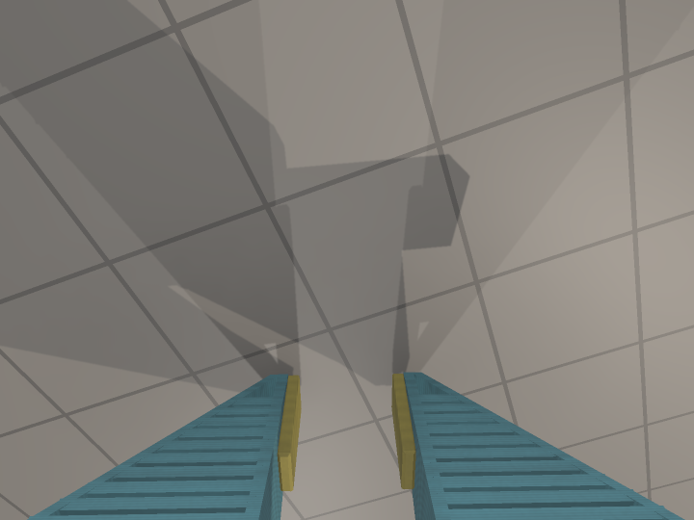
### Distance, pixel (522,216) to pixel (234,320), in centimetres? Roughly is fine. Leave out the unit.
6

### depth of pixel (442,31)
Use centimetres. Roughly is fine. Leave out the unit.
8

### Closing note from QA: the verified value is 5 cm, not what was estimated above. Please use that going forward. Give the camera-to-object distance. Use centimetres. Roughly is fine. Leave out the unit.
5

